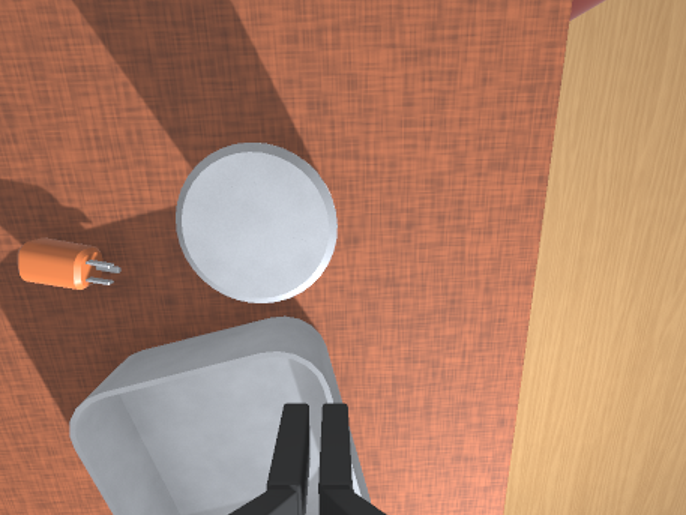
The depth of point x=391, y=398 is 12.5 inches.
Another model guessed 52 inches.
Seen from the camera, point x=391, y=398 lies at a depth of 12.5 inches.
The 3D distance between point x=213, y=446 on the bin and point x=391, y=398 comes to 6.5 inches.
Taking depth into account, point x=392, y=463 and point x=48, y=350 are 12.3 inches apart.
